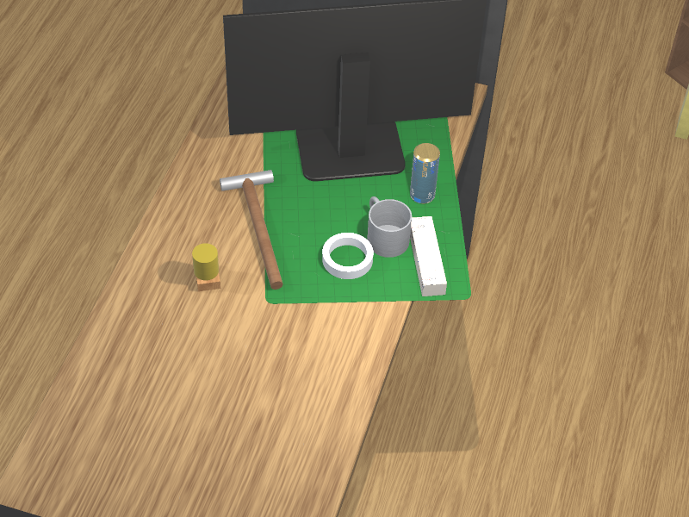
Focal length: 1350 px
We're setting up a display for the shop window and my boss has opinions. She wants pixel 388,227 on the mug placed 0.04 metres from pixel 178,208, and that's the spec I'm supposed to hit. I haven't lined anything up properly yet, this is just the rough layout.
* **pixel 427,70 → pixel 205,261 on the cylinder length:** 0.61 metres
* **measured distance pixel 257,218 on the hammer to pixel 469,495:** 0.87 metres
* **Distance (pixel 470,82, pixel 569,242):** 0.93 metres
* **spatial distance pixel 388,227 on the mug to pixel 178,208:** 0.44 metres
